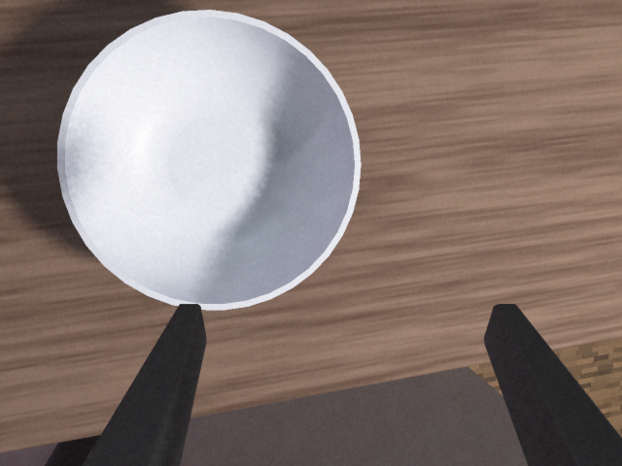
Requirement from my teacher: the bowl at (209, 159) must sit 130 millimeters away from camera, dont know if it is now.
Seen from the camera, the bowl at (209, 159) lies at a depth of 253 millimeters.
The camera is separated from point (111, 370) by 264 millimeters.
